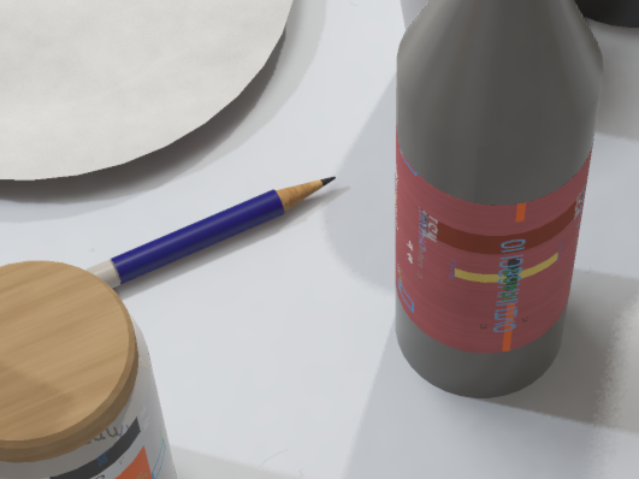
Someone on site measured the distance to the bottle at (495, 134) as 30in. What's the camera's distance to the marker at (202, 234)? 39.4in
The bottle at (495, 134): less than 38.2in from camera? yep
